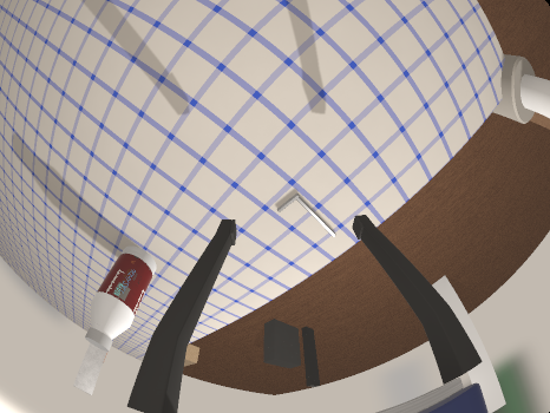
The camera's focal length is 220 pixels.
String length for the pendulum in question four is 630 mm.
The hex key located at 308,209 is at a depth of 208 mm.
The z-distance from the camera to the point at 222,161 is 185 mm.
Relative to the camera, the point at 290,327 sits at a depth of 1877 mm.
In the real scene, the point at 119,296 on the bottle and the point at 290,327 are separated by 2039 mm, point to point.
